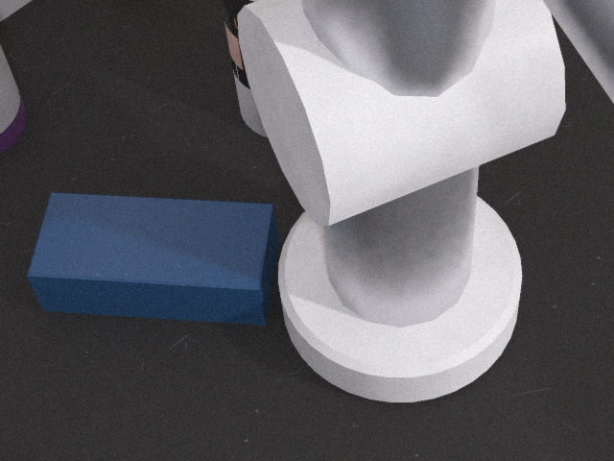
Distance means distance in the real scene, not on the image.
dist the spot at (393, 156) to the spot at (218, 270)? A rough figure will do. 0.19 m or so.
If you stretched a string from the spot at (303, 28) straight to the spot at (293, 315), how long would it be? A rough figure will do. It's about 0.2 m.
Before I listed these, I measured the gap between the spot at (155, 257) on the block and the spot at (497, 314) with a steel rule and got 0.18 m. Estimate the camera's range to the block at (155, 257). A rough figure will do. That's 0.63 m.
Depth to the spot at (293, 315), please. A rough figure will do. The camera is 0.62 m from the spot at (293, 315).
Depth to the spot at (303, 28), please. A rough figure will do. 0.46 m from the camera.
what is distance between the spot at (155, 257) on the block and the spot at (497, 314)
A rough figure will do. The stated value is 0.18 m.
